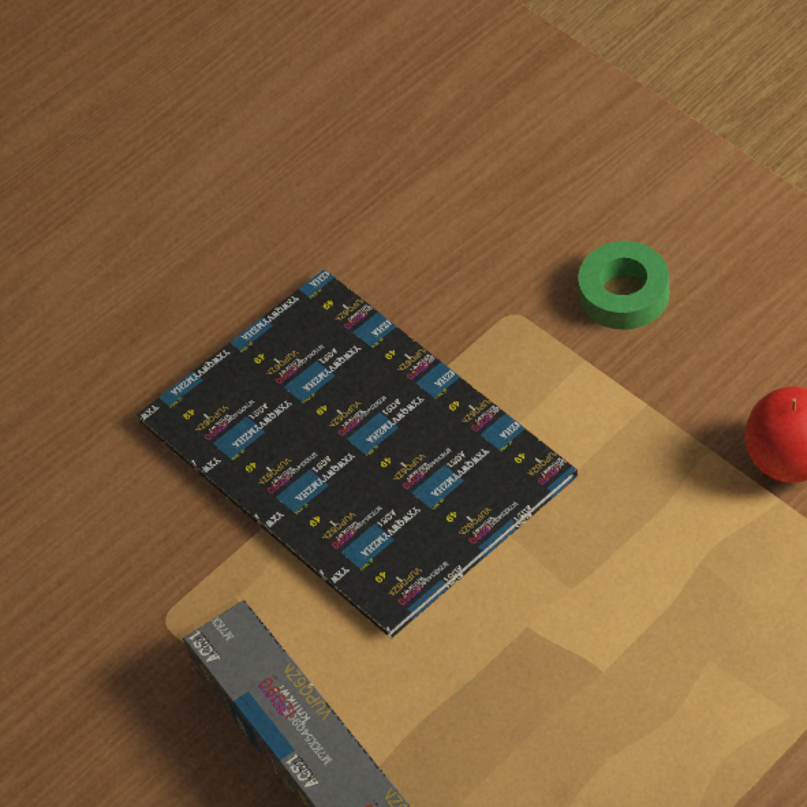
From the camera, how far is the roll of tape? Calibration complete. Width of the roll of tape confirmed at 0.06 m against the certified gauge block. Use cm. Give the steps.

Physical span = 6.0 cm, as given
Endpoints: (579, 285), (668, 285)
Span in the image = 668 - 579 = 89 px
Focal length ≈ 2490 px
Depth = focal length · physical span / span in the image = 2490 · 6.0 / 89 = 167.9 cm
